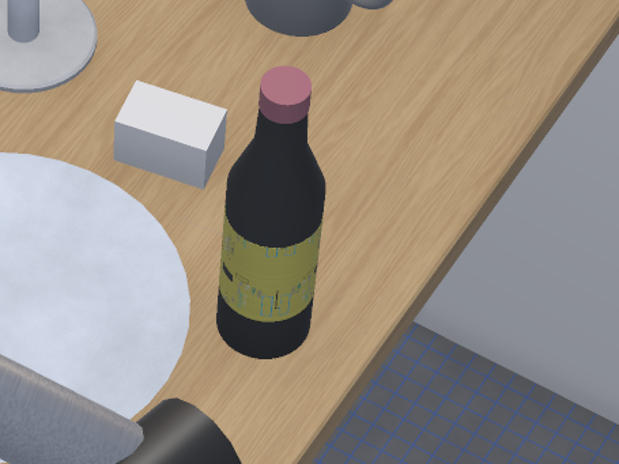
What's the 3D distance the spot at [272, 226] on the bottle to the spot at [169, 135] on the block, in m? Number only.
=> 0.19
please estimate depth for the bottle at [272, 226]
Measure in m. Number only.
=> 2.03
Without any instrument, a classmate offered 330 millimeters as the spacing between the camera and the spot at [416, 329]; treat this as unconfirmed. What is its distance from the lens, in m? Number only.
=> 3.19
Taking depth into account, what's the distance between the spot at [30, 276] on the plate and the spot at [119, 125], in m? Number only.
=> 0.12
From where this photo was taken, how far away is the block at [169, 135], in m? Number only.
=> 2.19
